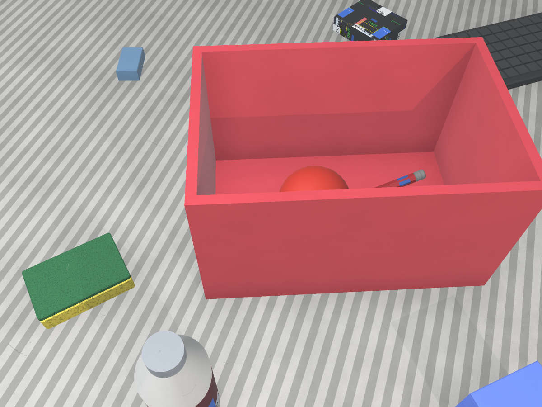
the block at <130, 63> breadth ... 34 millimeters
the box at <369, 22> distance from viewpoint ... 781 millimeters
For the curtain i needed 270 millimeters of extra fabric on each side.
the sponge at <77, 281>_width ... 67 millimeters
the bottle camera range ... 362 millimeters
